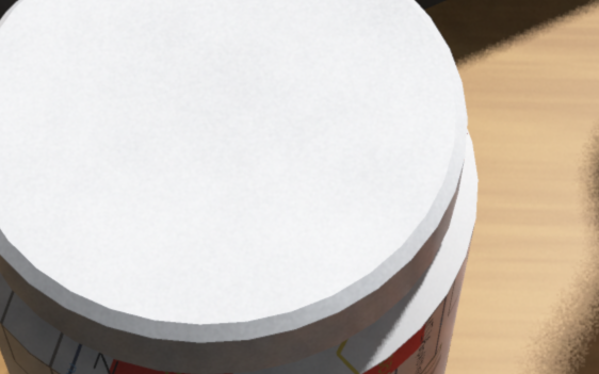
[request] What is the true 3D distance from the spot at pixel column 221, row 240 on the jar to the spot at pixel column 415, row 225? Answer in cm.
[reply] approx 3 centimetres
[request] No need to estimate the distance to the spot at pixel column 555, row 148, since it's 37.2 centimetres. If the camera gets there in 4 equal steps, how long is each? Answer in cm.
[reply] Going by the figure you gave, it's 9.3 centimetres.
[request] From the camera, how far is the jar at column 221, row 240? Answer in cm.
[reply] The depth is 23 centimetres.
